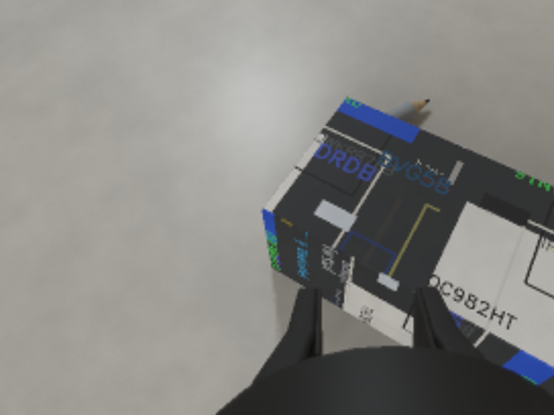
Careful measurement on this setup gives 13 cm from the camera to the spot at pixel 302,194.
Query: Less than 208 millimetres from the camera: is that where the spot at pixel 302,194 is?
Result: yes
